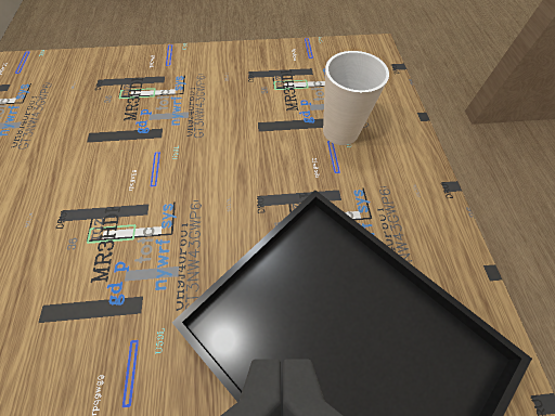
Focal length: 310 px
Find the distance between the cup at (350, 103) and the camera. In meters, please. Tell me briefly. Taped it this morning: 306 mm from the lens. From what you told me, 0.306 m.
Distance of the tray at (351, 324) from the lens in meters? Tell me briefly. Depth: 0.269 m.
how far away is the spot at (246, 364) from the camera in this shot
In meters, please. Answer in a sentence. The camera is 0.253 m from the spot at (246, 364).
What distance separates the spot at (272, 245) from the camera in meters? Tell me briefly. 0.304 m from the camera.
